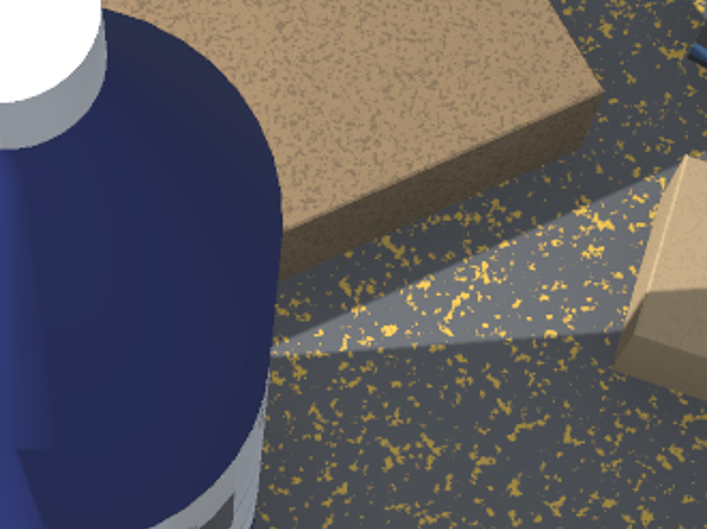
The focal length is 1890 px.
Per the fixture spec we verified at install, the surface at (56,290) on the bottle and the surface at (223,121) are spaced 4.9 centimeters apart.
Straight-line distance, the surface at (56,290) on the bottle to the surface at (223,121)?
4.9 centimeters
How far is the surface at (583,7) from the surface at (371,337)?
~13.7 centimeters
